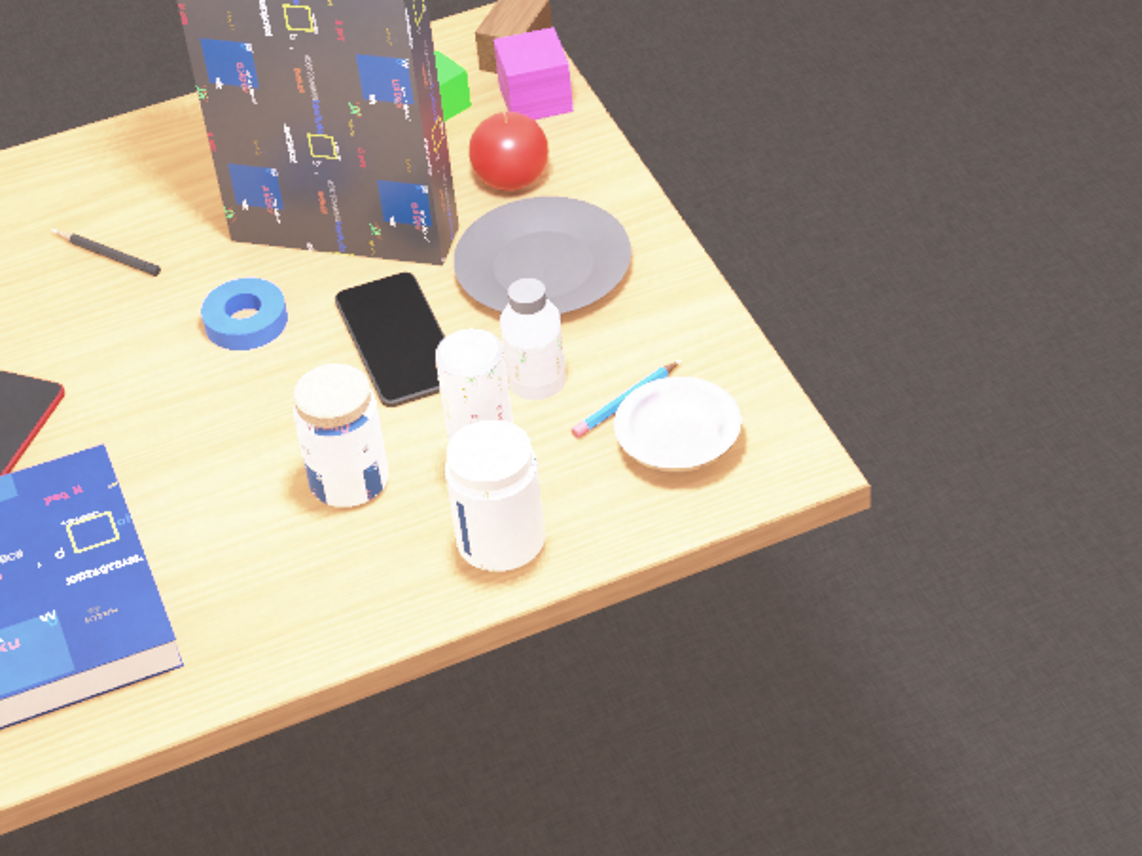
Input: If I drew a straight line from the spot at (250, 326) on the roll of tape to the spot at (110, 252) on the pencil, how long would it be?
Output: 18 centimeters or so.
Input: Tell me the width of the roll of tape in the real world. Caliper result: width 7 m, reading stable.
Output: 7 m can't be right. It looks like about 7 centimeters.
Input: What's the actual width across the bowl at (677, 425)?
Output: I'd put it at 10 centimeters.
